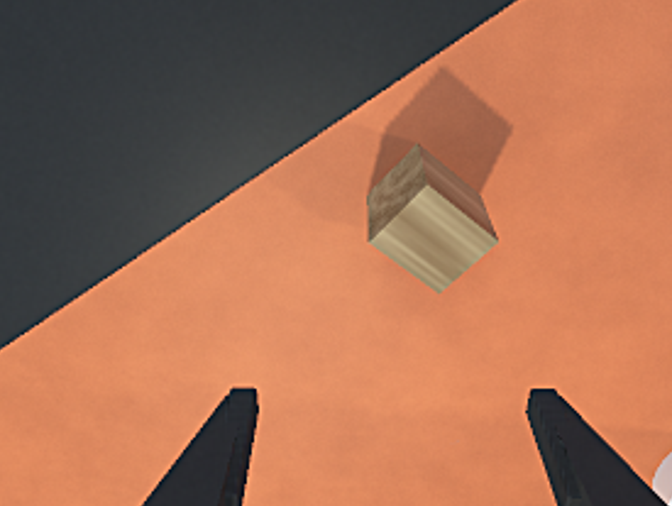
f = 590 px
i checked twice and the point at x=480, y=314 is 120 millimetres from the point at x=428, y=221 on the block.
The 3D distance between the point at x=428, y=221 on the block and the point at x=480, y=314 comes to 120 millimetres.
